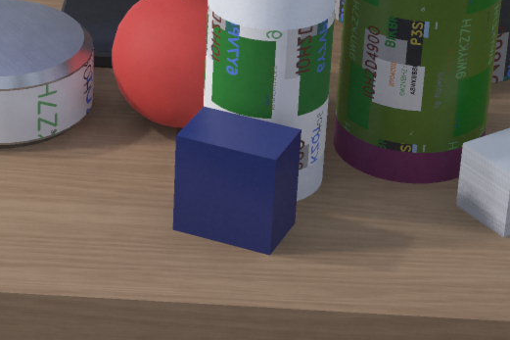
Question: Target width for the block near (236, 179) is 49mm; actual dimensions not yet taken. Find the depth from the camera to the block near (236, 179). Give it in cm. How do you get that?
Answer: Physical size ≈ 5.1 cm
Edges: (175, 166), (296, 195)
Size in pixels = √((296 - 175)² + (195 - 166)²) = 124 px
Focal length ≈ 1960 px
Distance = focal length · physical size / size in pixels = 1960 · 5.1 / 124 = 80.6 cm
